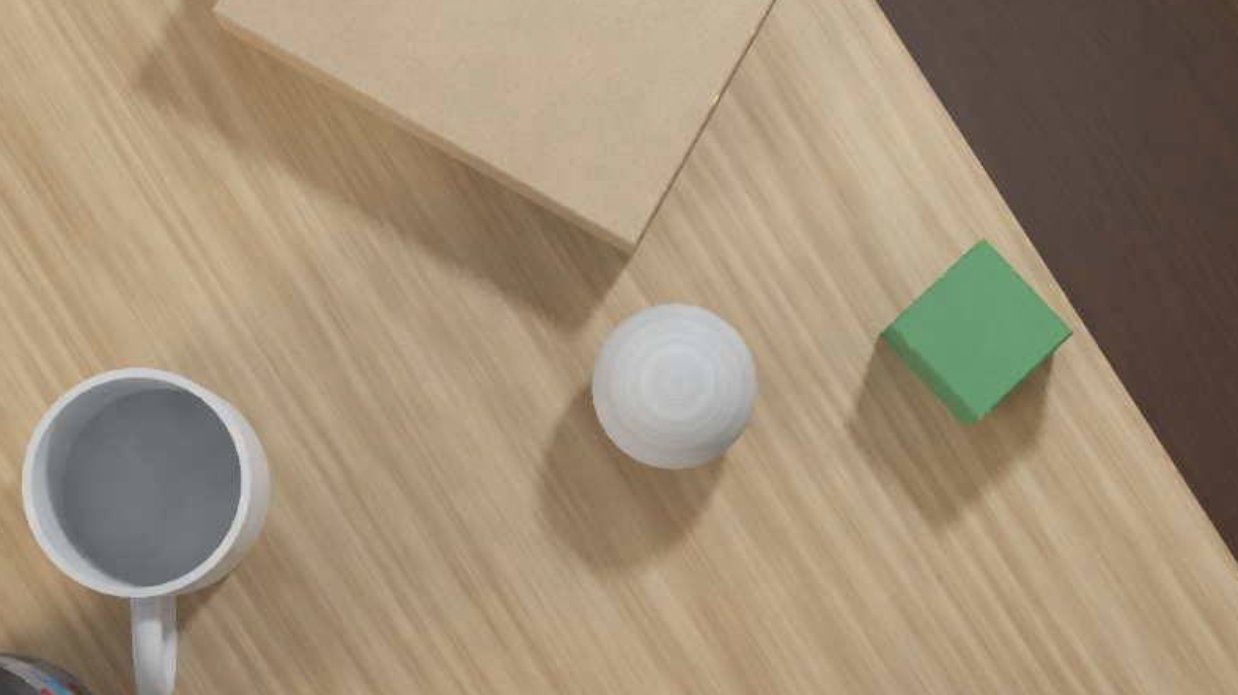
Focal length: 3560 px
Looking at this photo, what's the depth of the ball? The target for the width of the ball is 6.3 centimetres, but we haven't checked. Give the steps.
True size ≈ 5.6 cm
Edges: (616, 444), (733, 327)
Size in pixels = √((733 - 616)² + (444 - 327)²) = 165 px
Distance from the camera = focal length × true size / size in pixels = 3560 × 5.6 / 165 = 120.8 cm
